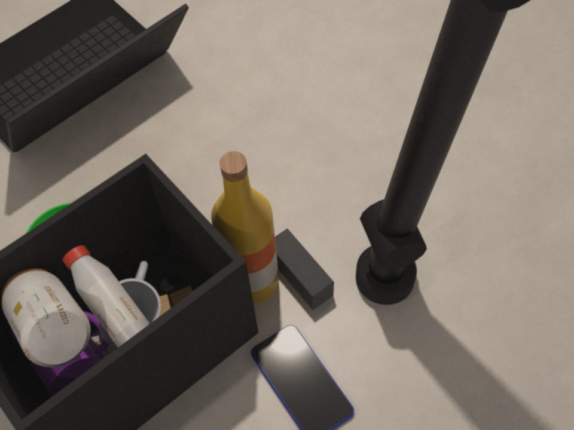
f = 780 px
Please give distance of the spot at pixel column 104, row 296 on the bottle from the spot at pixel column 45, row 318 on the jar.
I get 8 cm.
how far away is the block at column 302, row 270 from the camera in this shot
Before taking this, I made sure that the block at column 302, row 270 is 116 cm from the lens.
No need to estimate: it's 116 cm.
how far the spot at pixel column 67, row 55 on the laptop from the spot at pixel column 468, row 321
It comes to 86 cm.
